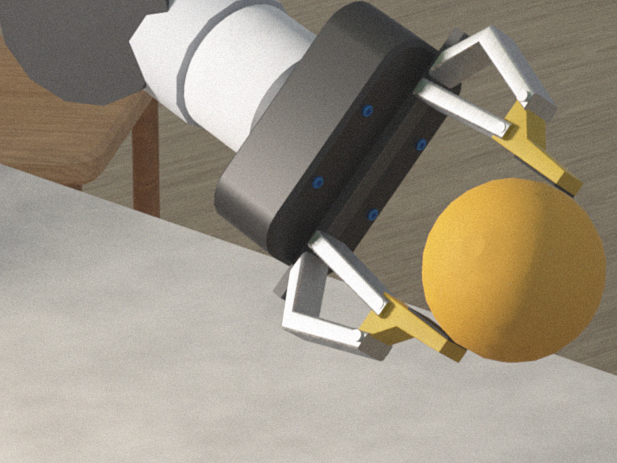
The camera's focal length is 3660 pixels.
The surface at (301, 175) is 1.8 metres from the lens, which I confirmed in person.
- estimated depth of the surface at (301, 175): 1.8 metres
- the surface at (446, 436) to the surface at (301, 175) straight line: 0.62 metres
